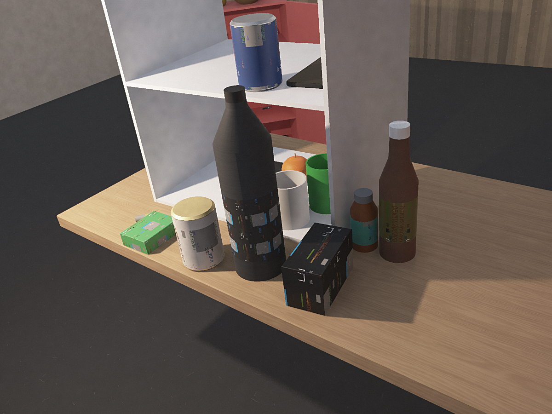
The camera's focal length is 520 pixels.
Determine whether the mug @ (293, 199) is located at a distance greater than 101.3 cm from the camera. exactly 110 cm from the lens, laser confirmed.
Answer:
Yep
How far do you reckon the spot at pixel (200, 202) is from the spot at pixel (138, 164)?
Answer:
239.2 cm
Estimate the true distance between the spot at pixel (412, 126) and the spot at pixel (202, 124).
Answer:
224.6 cm
